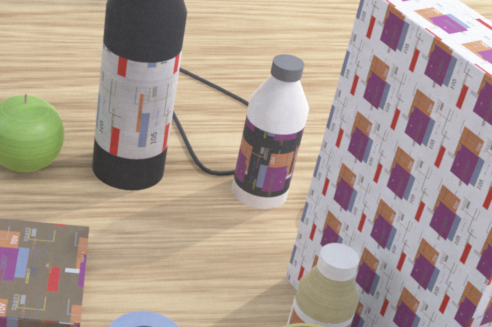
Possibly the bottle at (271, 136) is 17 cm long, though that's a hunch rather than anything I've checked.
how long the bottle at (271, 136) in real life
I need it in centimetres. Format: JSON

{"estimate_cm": 16.1}

